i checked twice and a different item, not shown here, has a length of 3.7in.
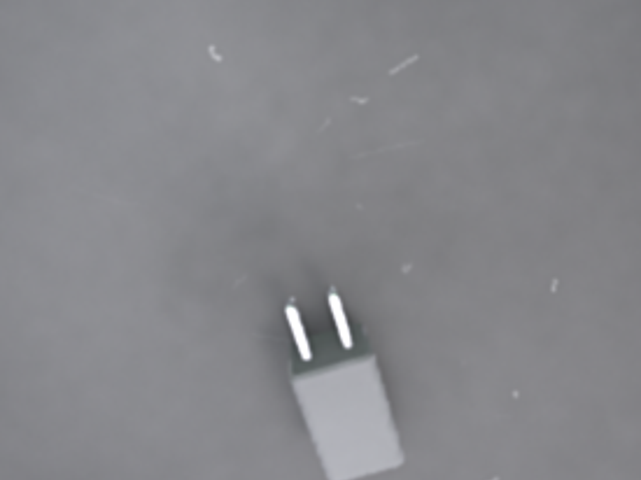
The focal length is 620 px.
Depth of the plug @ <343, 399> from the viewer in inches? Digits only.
7.1
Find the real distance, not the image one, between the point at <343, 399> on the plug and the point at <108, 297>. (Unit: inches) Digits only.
3
